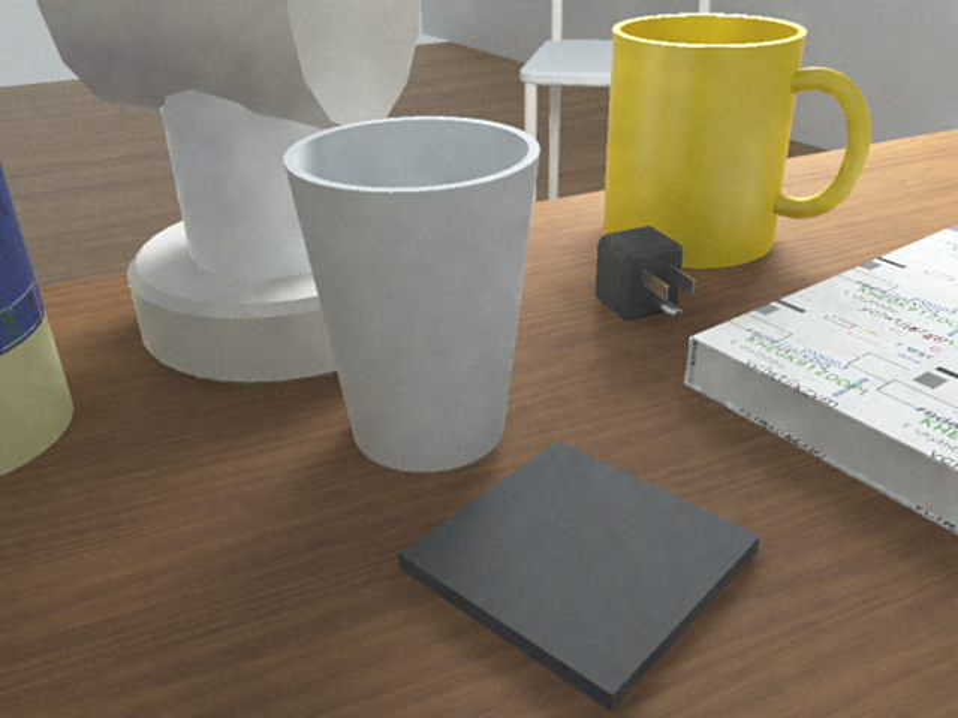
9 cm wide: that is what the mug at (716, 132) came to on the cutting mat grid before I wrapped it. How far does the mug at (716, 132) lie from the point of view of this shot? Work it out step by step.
Real size ≈ 9.0 cm (as stated)
Edges: (607, 136), (869, 149)
Size in the image = √((869 - 607)² + (149 - 136)²) = 262 px
Focal length ≈ 880 px
Distance = focal length · real size / size in the image = 880 · 9.0 / 262 = 30.2 cm
